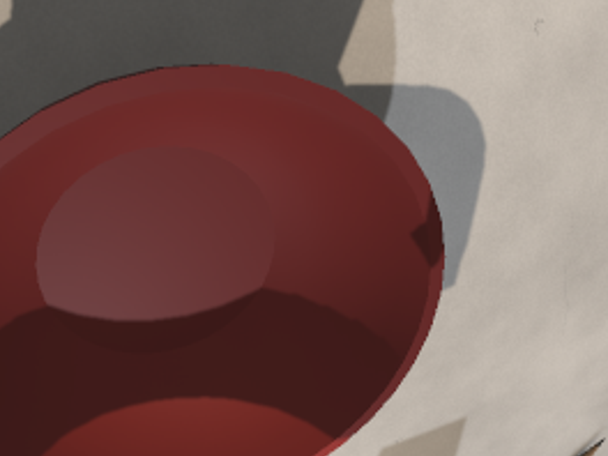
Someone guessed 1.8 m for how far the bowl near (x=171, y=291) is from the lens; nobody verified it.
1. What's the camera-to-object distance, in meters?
0.126 m
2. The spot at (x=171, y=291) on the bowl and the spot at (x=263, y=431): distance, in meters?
0.037 m
